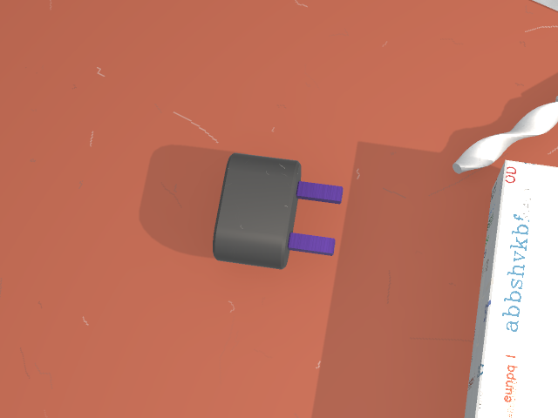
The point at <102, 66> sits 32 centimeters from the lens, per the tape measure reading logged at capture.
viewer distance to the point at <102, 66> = 32 centimeters
